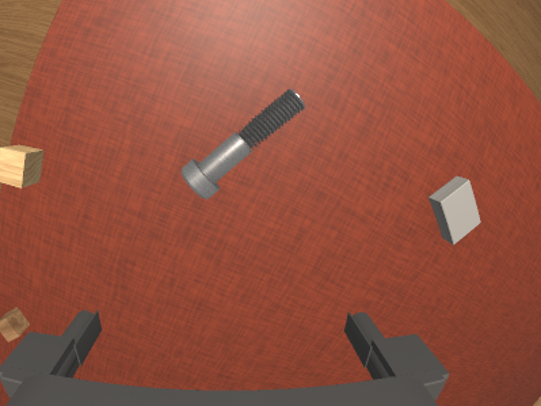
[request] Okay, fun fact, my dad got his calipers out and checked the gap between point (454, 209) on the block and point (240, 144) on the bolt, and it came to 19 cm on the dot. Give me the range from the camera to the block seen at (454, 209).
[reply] ~24.1 cm
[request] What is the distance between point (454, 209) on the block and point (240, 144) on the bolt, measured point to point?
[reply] 19 cm
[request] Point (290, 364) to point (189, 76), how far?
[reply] ~27.3 cm
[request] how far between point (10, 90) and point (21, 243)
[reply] ~125.9 cm
